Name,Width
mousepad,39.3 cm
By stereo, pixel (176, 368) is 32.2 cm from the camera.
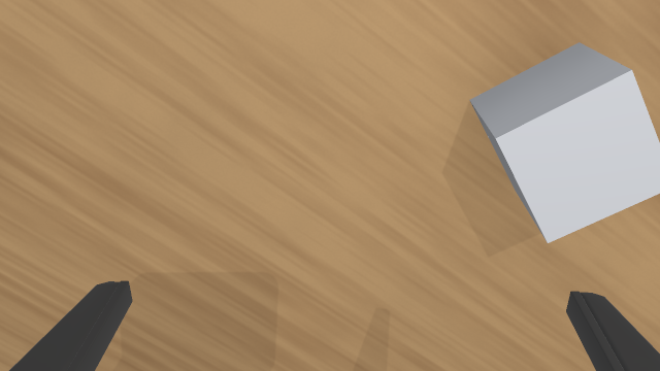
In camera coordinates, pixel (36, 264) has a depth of 29.6 cm.
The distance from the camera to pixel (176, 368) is 32.2 cm.
